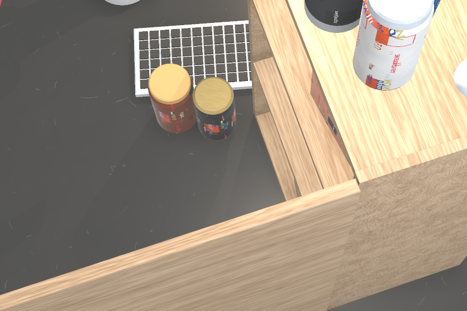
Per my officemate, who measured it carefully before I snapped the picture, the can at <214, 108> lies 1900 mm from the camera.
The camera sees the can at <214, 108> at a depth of 1900 mm.
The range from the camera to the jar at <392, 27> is 1010 mm.
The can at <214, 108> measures 85 mm across.
